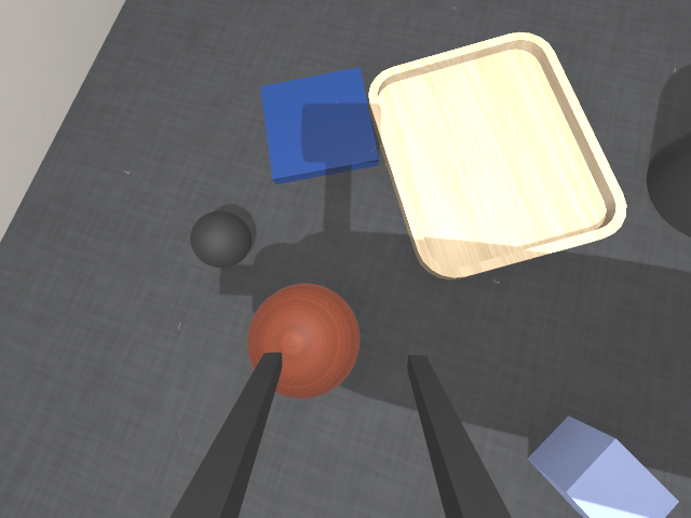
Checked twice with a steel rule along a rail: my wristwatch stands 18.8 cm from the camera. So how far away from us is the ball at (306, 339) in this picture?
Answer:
Approx. 15.5 cm.
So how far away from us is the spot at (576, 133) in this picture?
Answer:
Approx. 22.9 cm.
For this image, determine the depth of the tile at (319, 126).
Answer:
Approx. 24 cm.
